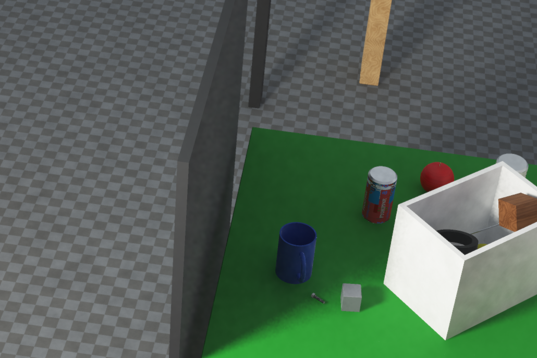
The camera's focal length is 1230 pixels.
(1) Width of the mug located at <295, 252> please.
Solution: 0.08 m.
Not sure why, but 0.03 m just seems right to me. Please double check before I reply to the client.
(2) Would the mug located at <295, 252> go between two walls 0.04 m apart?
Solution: Nope.
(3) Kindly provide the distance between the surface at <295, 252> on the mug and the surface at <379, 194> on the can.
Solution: 0.29 m.
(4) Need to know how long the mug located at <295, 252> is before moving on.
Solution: 0.13 m.
